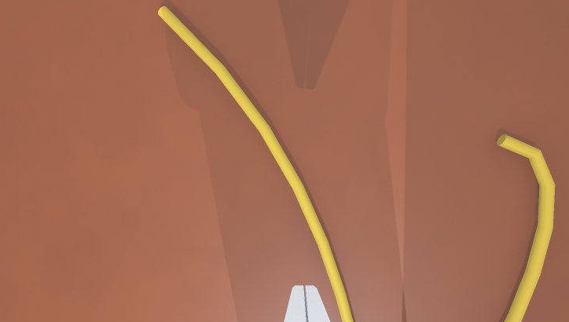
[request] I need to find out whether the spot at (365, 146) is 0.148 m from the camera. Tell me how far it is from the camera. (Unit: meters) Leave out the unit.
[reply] 0.194
